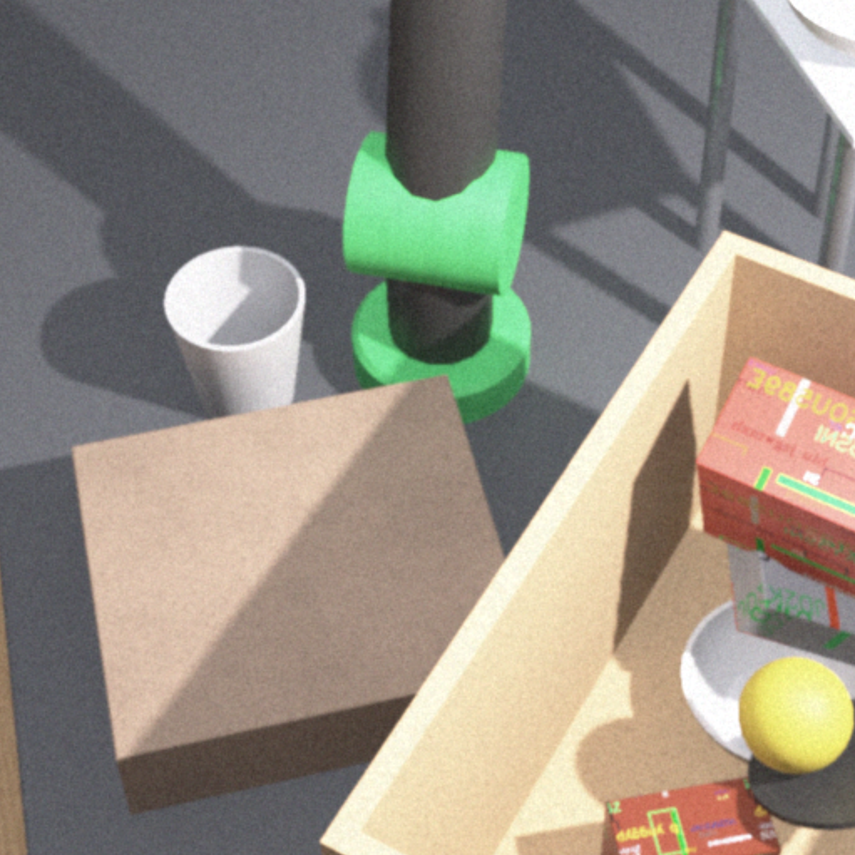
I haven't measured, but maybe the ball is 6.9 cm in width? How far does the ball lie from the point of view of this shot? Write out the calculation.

Physical span ≈ 5.5 cm
Endpoints: (738, 716), (852, 716)
Span in pixels = 852 - 738 = 114 px
Focal length ≈ 2060 px
Depth = focal length * physical span / span in pixels = 2060 * 5.5 / 114 = 99.4 cm
